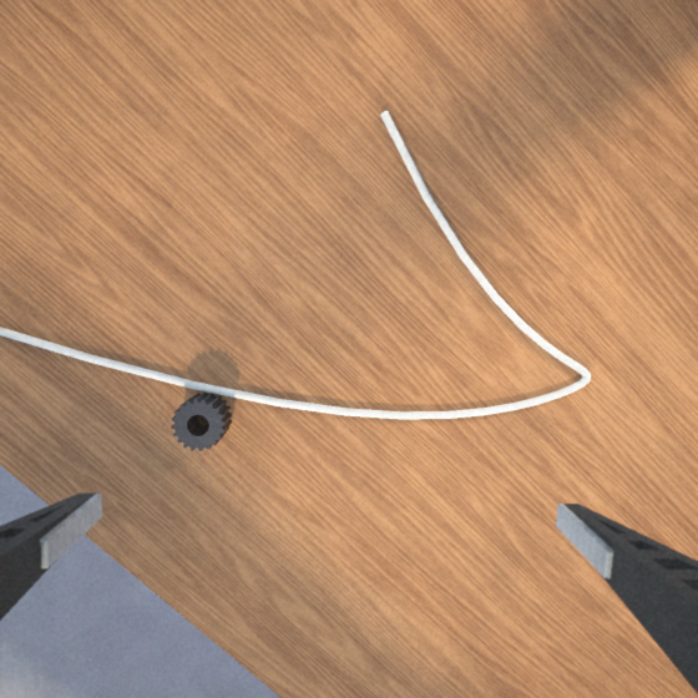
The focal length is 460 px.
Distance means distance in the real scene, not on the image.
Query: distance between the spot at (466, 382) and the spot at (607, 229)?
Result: ~13.4 cm
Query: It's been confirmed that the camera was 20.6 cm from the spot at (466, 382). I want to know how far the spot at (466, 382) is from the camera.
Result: 20.6 cm
